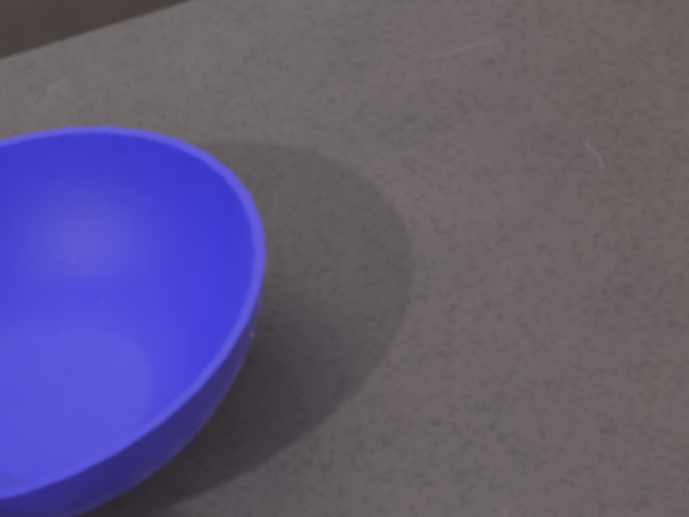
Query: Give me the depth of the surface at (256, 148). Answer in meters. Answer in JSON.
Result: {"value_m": 0.659}
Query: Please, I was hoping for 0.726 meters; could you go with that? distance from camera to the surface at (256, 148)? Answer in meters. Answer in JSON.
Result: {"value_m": 0.659}
